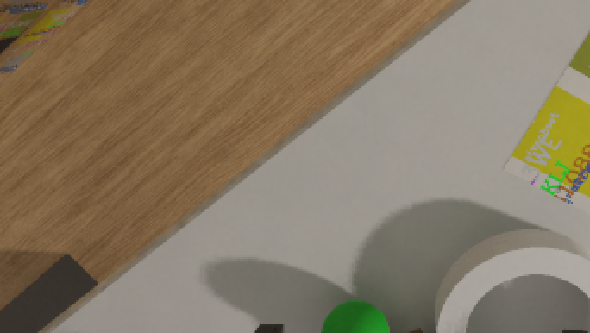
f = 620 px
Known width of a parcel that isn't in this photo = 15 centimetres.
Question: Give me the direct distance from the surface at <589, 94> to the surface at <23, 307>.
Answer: Roughly 116 centimetres.

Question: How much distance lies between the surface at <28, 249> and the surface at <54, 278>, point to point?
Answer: They're about 13 centimetres apart.

